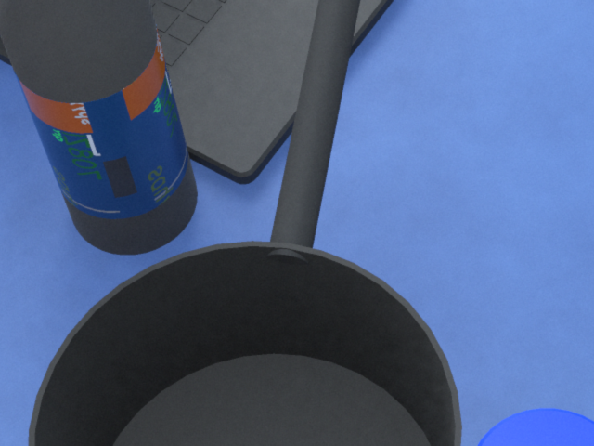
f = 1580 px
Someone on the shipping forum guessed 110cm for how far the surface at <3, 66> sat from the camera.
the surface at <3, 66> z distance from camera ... 99.3cm
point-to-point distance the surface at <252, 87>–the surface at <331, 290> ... 20.3cm
